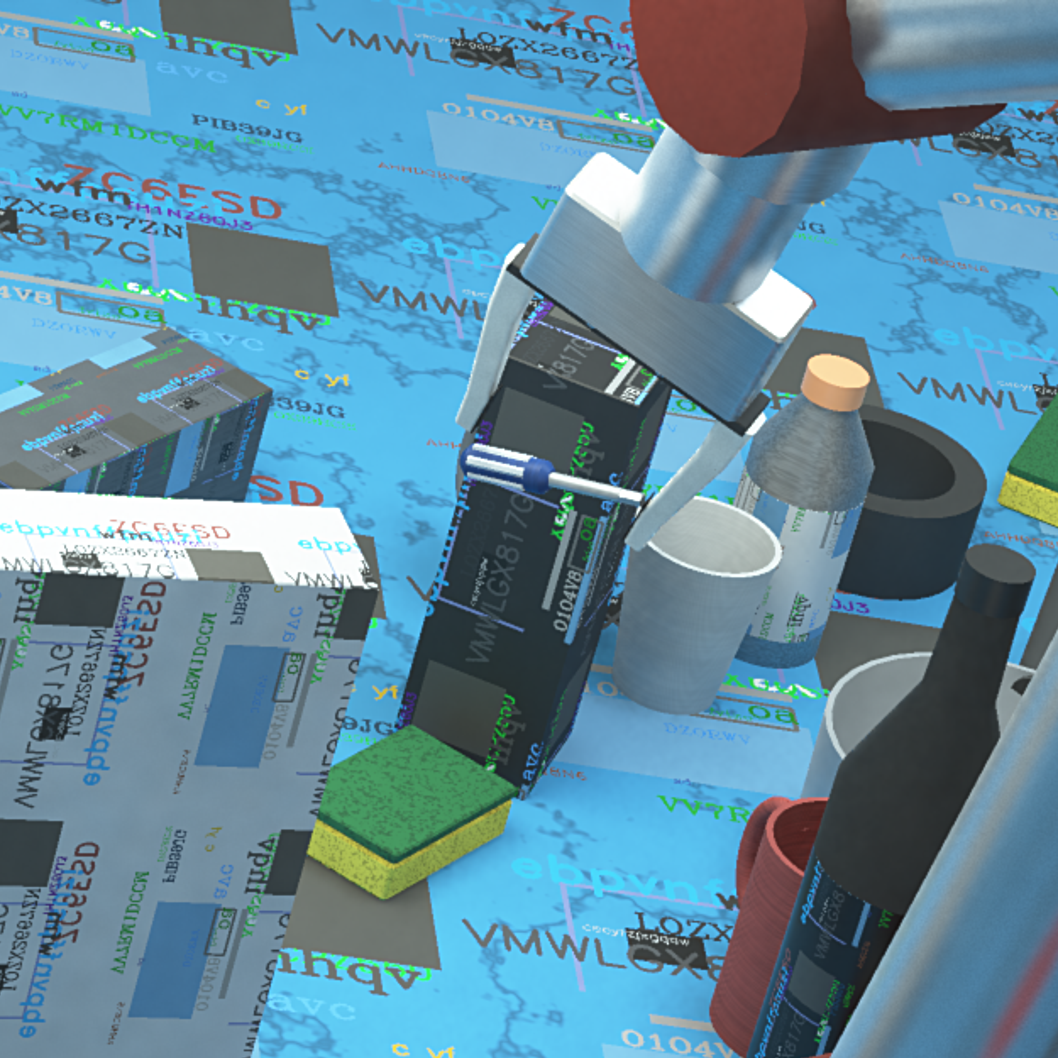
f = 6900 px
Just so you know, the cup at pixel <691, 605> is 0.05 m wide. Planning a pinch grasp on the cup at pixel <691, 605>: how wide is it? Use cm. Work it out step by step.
Physical span ≈ 5.0 cm (given)
Answer: 5.0 cm
